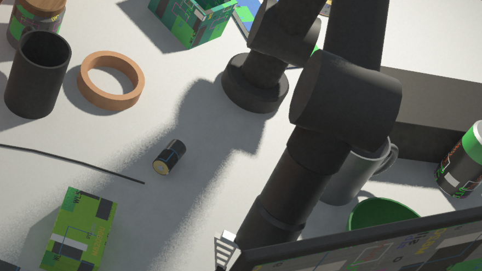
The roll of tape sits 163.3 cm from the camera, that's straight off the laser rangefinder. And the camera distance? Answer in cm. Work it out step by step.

Distance from the camera ≈ 163.3 cm, as given
There's nothing to calculate: the depth is 163.3 cm.
